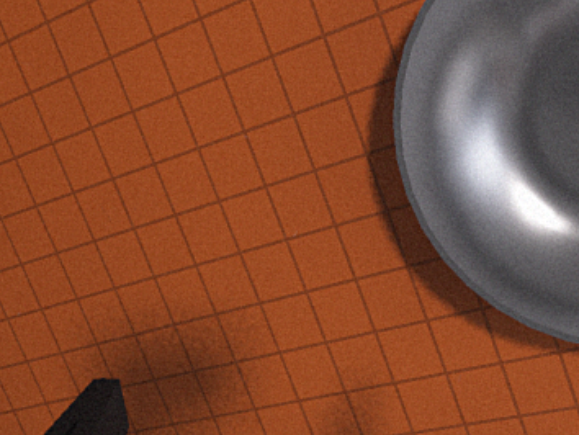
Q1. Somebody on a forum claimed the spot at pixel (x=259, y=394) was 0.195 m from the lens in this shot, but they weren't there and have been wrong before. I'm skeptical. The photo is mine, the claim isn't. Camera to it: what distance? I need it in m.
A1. ~0.437 m.

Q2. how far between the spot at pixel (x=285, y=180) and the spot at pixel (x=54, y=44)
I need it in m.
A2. ~0.138 m.

